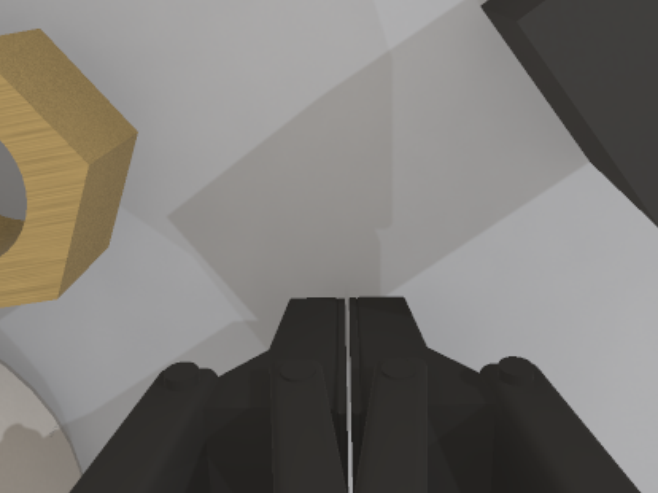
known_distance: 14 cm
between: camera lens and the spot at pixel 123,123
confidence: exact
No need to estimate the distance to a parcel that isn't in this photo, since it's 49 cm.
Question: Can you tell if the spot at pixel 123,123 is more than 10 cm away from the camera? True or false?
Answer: true

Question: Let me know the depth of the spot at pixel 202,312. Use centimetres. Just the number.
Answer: 16

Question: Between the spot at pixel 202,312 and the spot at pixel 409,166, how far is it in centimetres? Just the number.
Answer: 6

